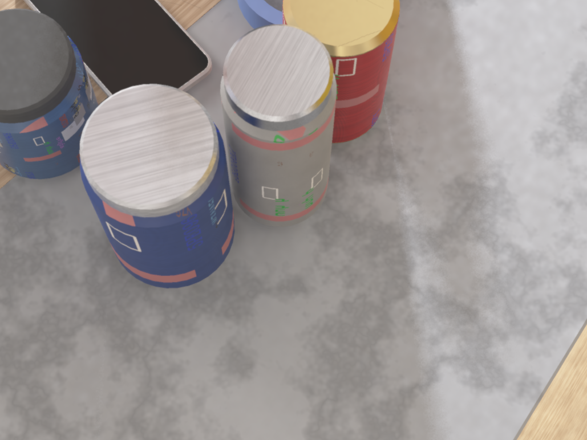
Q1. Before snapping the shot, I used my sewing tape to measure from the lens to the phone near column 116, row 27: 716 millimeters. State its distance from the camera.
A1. 716 millimeters

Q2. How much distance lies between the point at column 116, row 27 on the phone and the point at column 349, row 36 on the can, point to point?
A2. About 201 millimeters

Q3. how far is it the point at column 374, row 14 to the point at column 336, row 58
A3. About 33 millimeters

